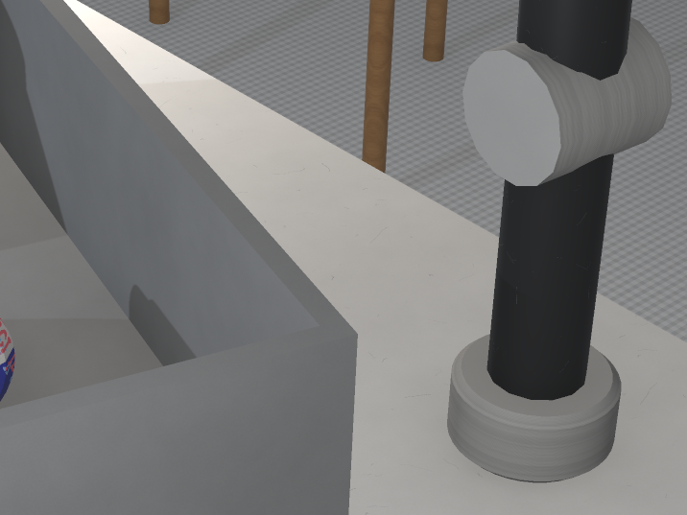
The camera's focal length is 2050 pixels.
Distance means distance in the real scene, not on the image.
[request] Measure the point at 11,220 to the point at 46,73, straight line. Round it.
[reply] 8 cm.
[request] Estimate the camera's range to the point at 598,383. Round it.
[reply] 87 cm.
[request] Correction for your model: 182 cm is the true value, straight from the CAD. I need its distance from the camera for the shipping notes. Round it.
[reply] 182 cm.
